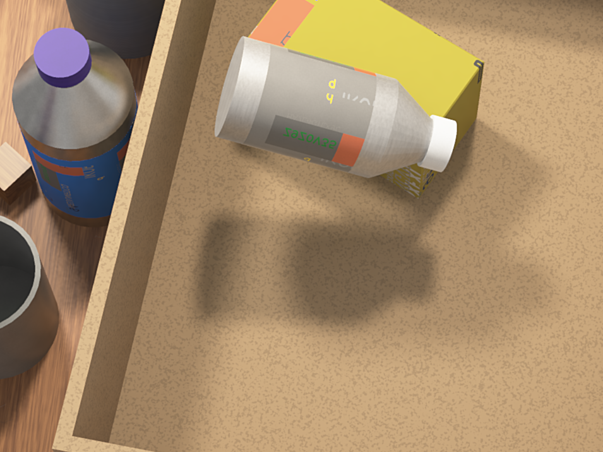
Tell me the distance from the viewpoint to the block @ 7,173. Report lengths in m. 1.264
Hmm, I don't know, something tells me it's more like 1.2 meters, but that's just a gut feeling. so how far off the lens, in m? 1.264
